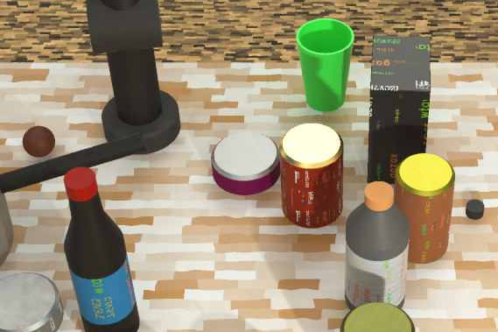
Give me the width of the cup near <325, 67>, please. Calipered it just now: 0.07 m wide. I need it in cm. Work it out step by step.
True size ≈ 7.0 cm, as given
No estimate is needed, so the answer is 7.0 cm.
